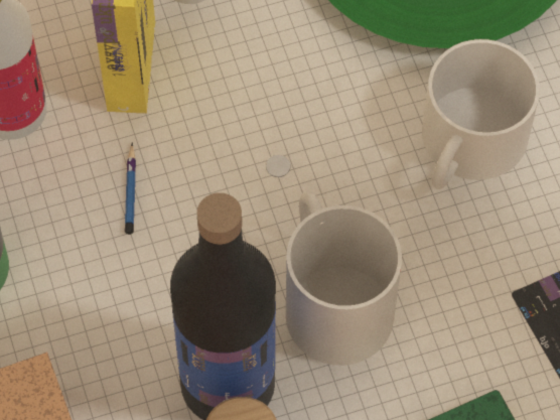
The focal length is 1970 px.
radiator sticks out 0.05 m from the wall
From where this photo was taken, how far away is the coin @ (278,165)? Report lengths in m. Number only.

1.67

